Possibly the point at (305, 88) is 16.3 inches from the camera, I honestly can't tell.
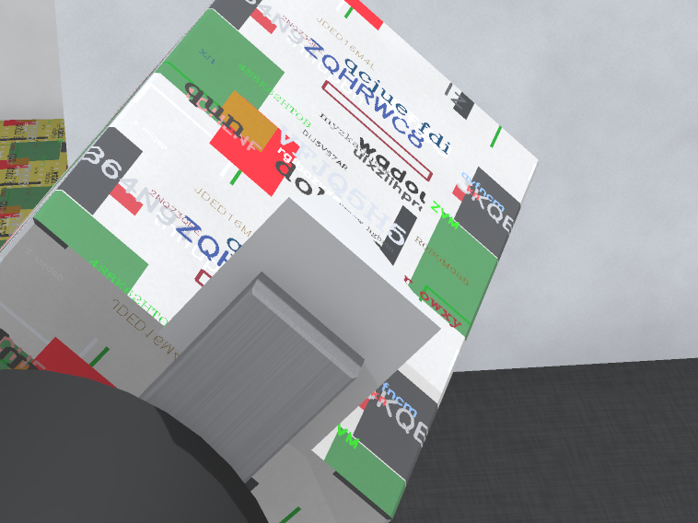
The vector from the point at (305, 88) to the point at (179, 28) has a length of 19.3 inches.
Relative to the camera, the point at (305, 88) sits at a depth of 14.7 inches.
